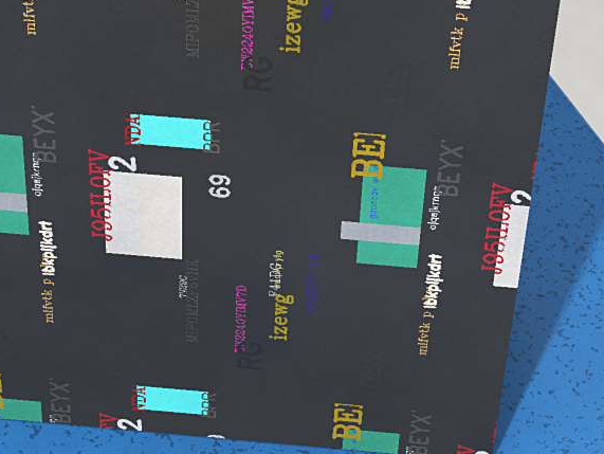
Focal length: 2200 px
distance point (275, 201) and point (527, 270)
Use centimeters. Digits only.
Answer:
11.8
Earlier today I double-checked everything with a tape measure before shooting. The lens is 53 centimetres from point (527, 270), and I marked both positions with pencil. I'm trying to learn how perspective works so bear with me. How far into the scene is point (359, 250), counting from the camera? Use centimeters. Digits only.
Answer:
44.4
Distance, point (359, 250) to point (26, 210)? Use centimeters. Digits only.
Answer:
6.7
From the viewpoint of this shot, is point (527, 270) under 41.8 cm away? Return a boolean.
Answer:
False
